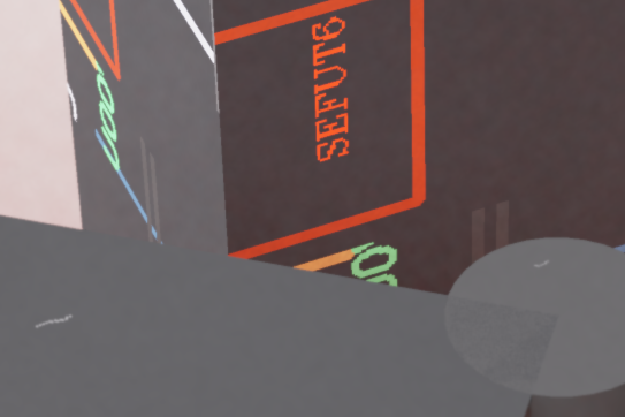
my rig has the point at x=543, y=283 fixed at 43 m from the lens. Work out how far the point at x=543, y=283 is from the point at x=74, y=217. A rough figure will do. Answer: 0.67 m.
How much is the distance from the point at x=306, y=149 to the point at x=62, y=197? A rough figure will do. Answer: 0.49 m.
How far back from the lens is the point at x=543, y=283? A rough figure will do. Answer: Roughly 0.29 m. The 43 m figure must have the wrong number or unit.
